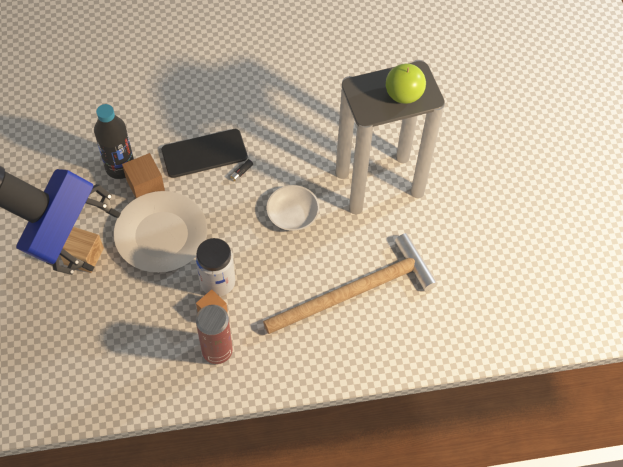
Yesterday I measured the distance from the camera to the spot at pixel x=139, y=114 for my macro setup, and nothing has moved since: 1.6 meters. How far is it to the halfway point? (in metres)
It works out to 0.8 meters.
